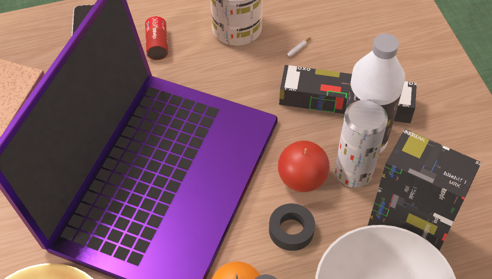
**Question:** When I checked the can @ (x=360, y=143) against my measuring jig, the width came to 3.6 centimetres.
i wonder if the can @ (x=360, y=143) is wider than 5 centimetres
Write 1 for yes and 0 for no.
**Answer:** 0

